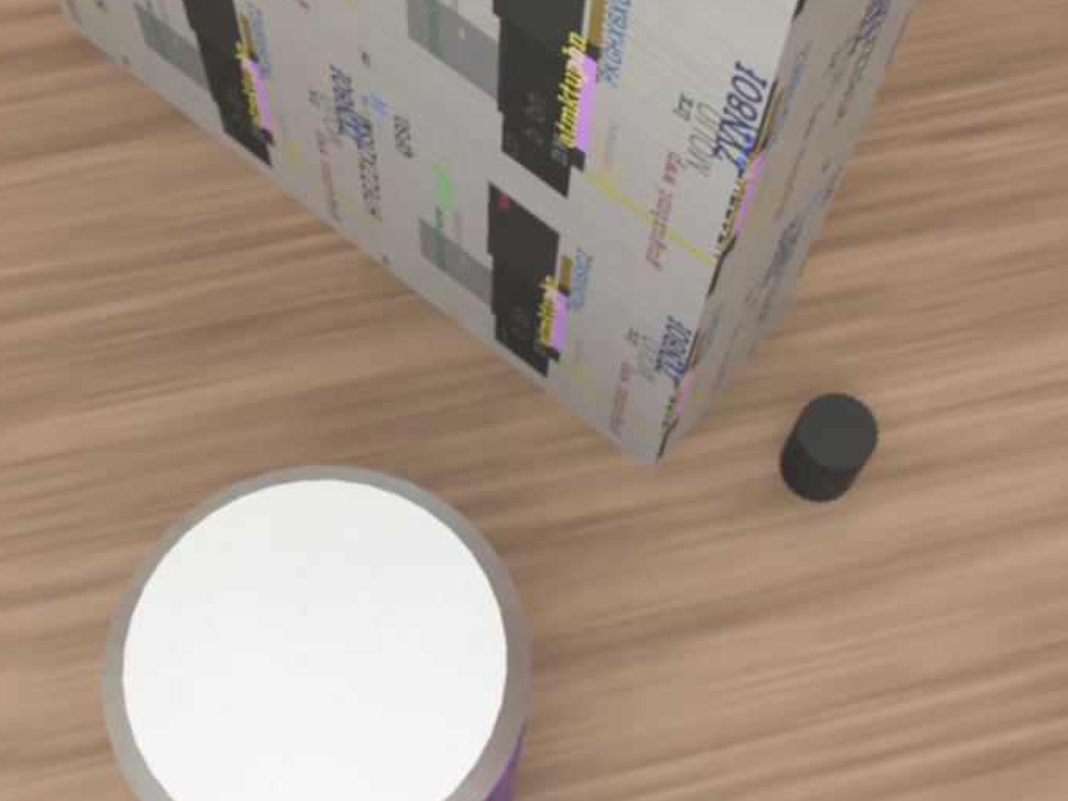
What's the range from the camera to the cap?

14.8 in

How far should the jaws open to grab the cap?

0.7 in

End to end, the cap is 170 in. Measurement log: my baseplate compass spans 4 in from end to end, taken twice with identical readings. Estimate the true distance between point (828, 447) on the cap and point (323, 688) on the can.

6.4 in

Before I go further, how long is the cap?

Roughly 1.1 in. The 170 in figure must have the wrong number or unit.

